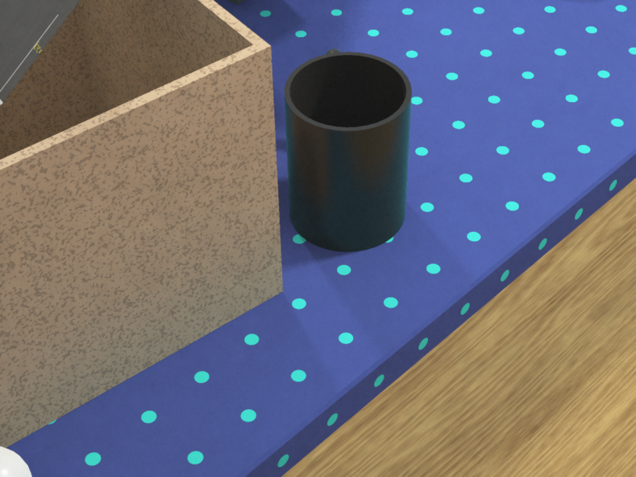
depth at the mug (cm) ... 67
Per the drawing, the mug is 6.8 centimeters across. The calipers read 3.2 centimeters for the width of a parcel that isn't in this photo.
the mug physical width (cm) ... 6.8
